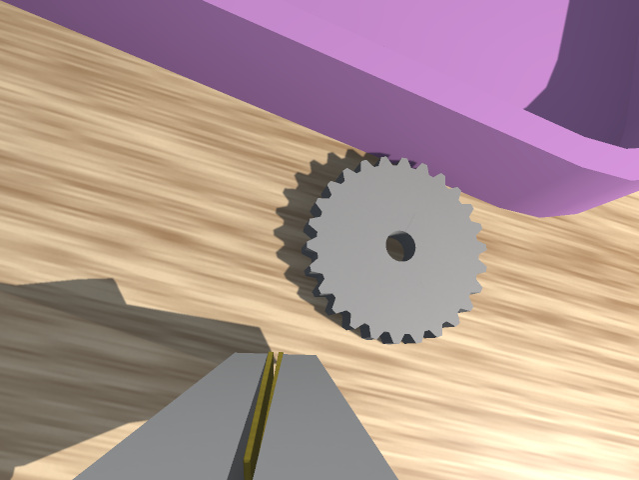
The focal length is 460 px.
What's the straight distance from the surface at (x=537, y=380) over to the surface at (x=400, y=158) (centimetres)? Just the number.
6.6
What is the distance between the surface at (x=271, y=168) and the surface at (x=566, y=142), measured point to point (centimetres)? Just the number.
6.6
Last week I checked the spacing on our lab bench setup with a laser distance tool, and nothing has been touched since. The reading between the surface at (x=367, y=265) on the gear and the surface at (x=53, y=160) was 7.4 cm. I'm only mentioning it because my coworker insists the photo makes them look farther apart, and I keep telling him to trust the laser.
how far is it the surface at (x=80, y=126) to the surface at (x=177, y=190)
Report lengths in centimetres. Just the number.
2.6
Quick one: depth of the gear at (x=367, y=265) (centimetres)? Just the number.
10.5
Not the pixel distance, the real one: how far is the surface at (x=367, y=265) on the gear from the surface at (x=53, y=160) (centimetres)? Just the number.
7.4
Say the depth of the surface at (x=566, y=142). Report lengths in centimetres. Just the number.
9.8
